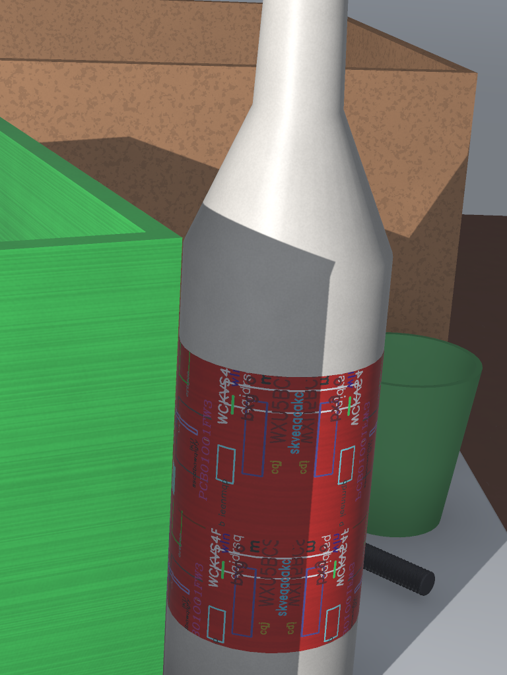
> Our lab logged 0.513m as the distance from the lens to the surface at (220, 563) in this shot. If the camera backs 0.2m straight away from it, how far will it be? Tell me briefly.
Going by the figure you gave, it's 0.713m.
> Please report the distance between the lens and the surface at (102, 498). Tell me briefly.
The camera is separated from the surface at (102, 498) by 0.399m.
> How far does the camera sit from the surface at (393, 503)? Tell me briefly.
The camera is separated from the surface at (393, 503) by 0.694m.
